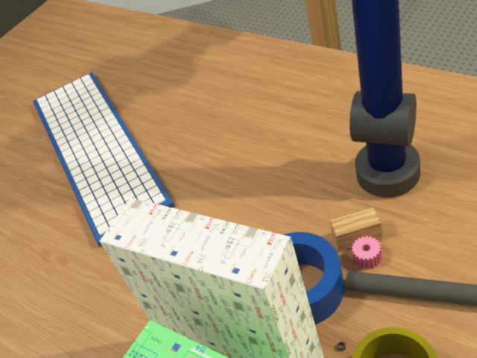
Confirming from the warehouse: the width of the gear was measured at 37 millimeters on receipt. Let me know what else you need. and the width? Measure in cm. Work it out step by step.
Actual size = 3.7 cm (as stated)
There's nothing to calculate: the width is 3.7 cm.
